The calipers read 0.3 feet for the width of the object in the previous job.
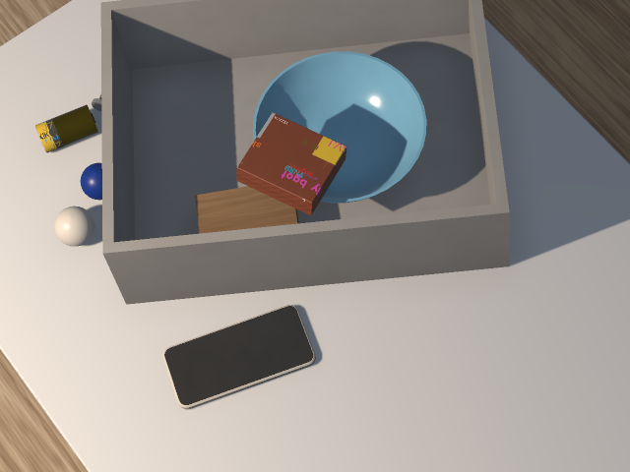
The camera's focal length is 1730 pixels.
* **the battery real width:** 0.1 feet.
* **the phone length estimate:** 0.5 feet.
